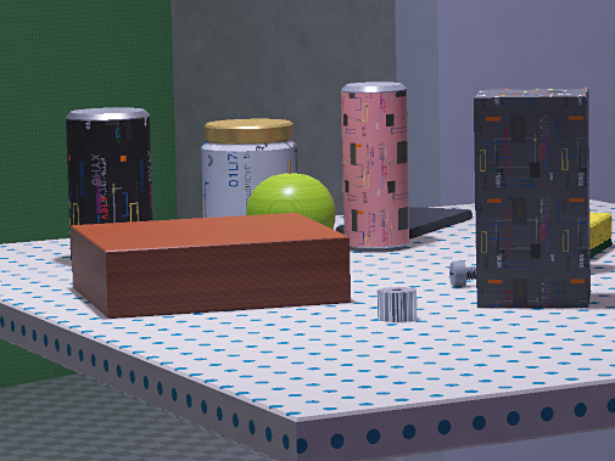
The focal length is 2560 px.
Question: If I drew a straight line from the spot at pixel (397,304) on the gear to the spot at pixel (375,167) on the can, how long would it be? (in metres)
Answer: Approximately 0.34 m.

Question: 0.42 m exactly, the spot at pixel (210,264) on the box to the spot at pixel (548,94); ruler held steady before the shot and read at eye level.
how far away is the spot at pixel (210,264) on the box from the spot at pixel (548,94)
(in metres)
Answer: 0.42 m.

